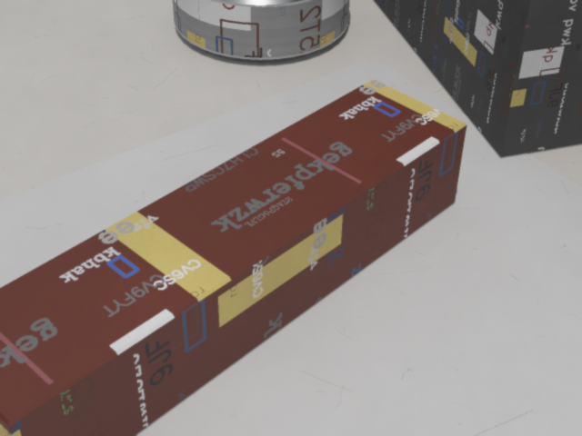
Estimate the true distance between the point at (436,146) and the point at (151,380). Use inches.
Around 5 inches.
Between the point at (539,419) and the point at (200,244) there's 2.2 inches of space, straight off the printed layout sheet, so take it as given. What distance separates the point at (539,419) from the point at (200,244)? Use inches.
2.2 inches, as you mentioned.
